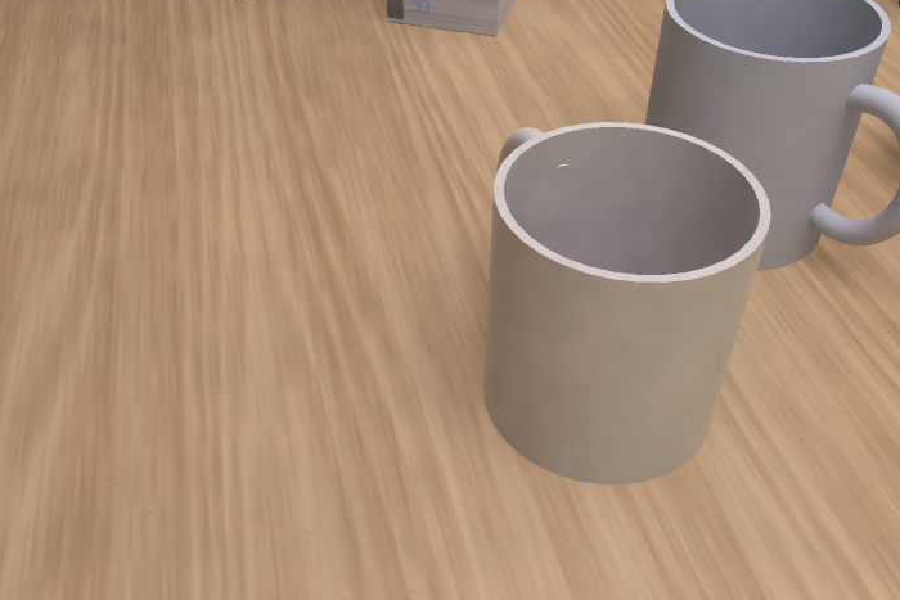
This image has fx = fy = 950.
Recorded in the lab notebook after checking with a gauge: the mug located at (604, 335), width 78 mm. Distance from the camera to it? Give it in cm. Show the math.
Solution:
Physical size = 7.8 cm (from the question)
Endpoints: (488, 281), (739, 325)
Size in pixels = sqrt((739 - 488)**2 + (325 - 281)**2) = 255 px
Distance from the camera = focal length * physical size / size in pixels = 950 * 7.8 / 255 = 29.1 cm
